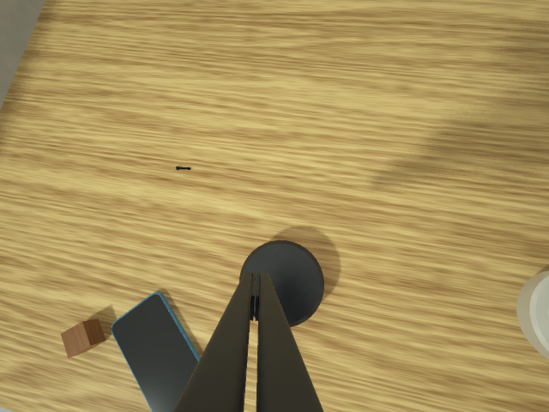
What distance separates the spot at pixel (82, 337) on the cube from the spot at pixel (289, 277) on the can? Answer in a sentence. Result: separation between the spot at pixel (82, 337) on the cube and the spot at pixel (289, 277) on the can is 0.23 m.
The direct distance between the spot at pixel (82, 337) on the cube and the spot at pixel (289, 277) on the can works out to 0.23 m.

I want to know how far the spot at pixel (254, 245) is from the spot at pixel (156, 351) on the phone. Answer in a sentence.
Measured point to point, the spot at pixel (156, 351) on the phone and the spot at pixel (254, 245) are 0.155 m apart.

